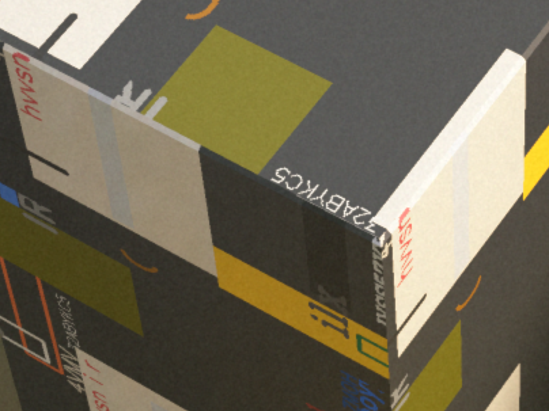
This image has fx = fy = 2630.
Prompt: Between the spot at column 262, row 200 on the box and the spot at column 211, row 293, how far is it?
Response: 41 mm

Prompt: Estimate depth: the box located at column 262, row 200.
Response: 412 mm

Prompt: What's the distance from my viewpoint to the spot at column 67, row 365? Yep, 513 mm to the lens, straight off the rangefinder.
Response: 513 mm

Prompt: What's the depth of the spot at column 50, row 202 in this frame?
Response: 461 mm

